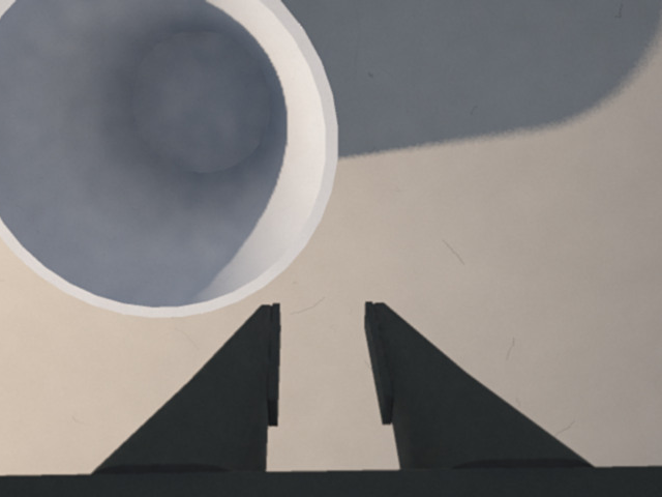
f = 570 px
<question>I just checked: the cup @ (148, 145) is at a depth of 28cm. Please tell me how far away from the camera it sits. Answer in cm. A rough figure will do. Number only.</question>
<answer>28</answer>
